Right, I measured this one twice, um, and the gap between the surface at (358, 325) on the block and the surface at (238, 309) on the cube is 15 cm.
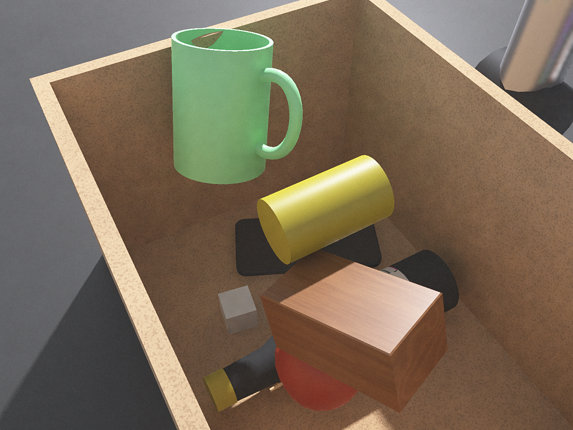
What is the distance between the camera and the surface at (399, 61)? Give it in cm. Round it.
36 cm
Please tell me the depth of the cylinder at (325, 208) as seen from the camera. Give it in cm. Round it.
27 cm
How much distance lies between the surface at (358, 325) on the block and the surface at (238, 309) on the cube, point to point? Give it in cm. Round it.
15 cm
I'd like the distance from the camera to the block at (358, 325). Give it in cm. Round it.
24 cm
